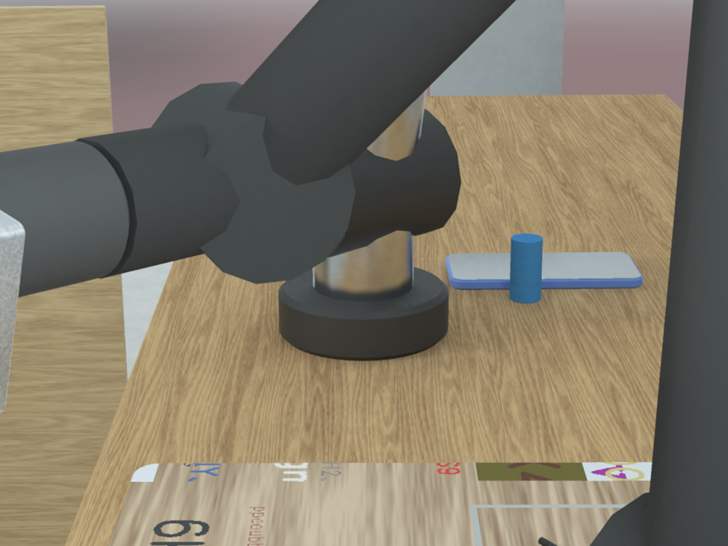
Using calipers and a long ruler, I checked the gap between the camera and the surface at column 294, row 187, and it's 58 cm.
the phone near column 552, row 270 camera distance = 135 cm
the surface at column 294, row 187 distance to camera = 58 cm
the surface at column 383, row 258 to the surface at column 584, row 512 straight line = 32 cm
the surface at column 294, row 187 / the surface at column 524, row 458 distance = 46 cm
